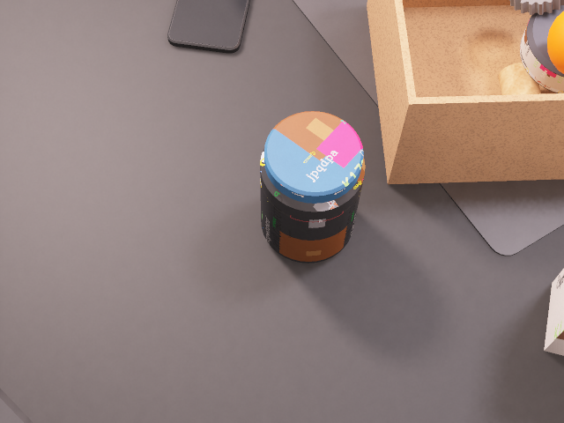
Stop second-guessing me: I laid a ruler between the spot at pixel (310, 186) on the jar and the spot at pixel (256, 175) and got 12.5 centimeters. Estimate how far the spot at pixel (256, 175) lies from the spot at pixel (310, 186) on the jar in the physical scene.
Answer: 12.5 centimeters.
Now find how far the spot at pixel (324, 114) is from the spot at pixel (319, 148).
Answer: 2.6 centimeters.
